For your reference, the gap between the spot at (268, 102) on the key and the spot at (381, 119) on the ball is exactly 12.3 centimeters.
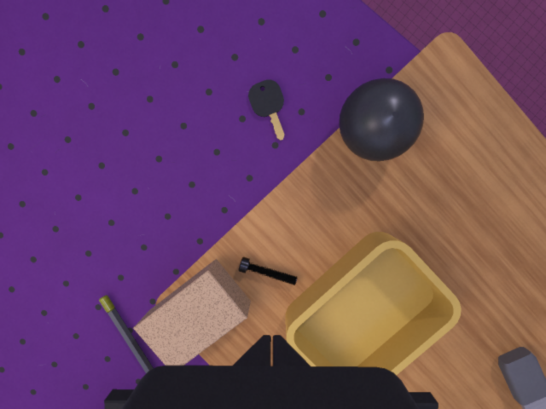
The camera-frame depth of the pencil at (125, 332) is 35.6 centimeters.
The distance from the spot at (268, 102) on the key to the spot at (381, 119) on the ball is 12.3 centimeters.
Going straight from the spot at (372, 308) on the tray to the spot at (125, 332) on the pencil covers 27.7 centimeters.
